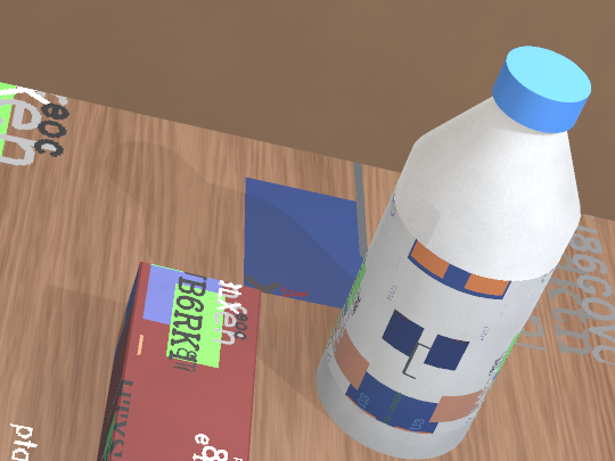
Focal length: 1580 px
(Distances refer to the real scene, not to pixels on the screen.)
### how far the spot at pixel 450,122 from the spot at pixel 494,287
Roughly 0.059 m.

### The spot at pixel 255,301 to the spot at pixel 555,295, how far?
Roughly 0.178 m.

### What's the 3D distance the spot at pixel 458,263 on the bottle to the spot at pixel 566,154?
Roughly 0.052 m.

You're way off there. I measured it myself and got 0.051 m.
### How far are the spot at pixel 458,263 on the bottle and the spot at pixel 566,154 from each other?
0.051 m.

